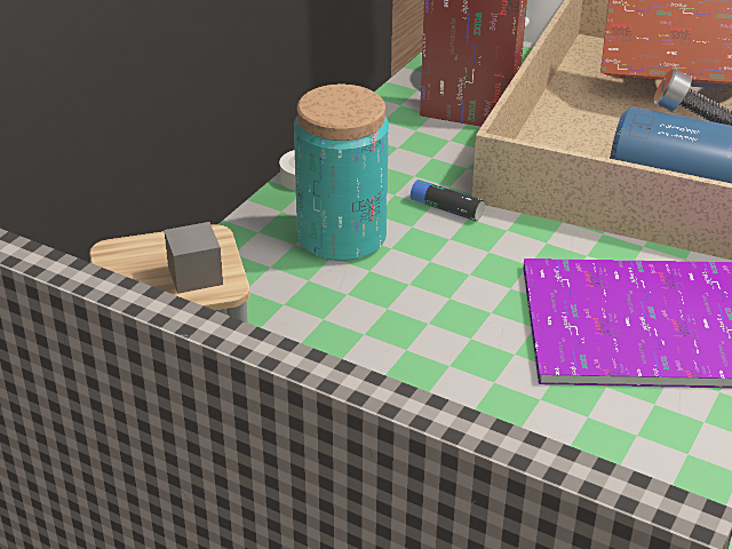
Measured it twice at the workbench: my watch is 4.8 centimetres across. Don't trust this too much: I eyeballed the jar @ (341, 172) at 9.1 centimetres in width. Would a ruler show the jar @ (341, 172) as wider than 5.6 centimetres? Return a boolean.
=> true
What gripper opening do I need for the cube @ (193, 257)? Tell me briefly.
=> Around 3.8 centimetres across.
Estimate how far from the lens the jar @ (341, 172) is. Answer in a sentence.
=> It's 106.4 centimetres away.
